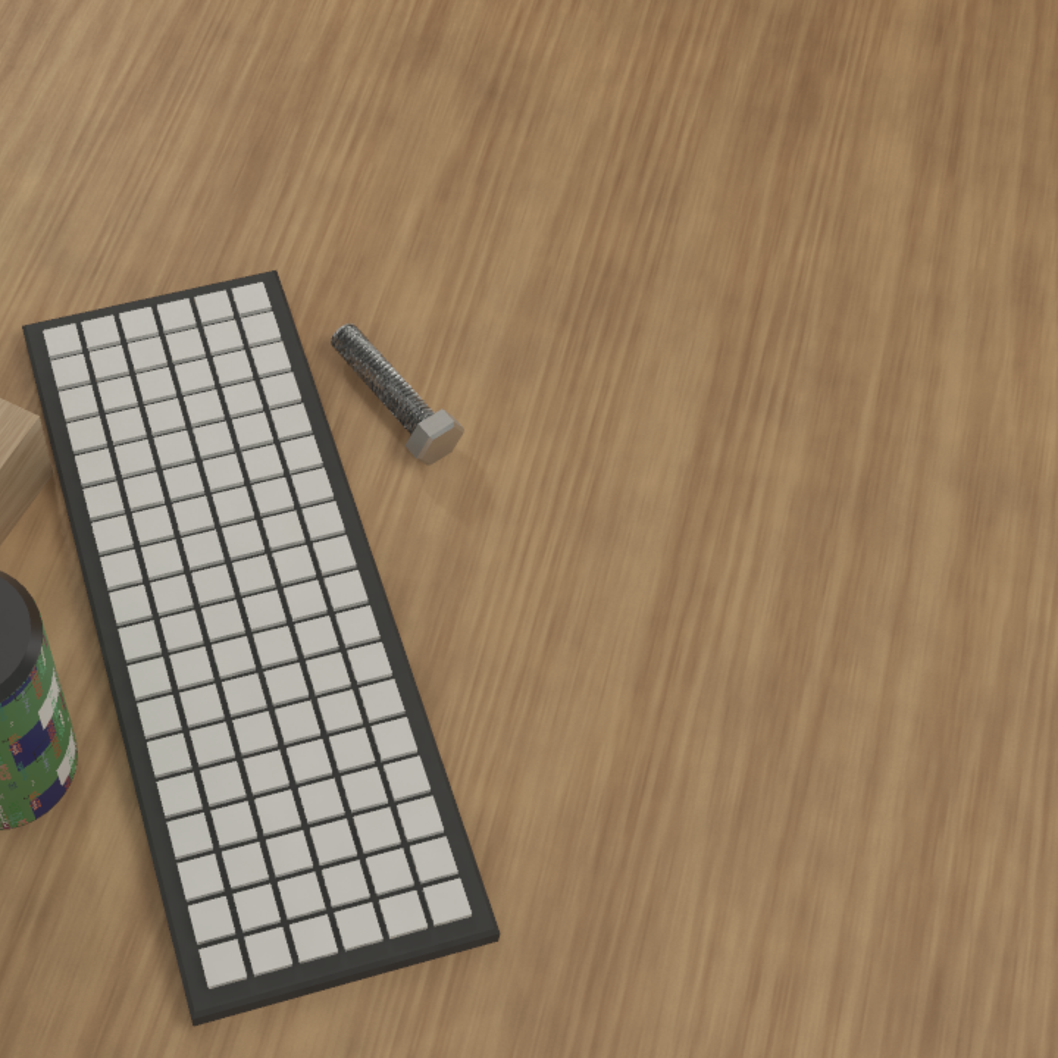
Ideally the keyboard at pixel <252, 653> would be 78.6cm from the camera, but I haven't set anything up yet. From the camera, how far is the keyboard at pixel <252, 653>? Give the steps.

Real size ≈ 12.8 cm
Edges: (108, 675), (388, 606)
Size in pixels = √((388 − 108)² + (675 − 606)²) = 288 px
Focal length ≈ 1880 px
Depth = focal length × real size ÷ size in pixels = 1880 × 12.8 ÷ 288 = 83.6 cm
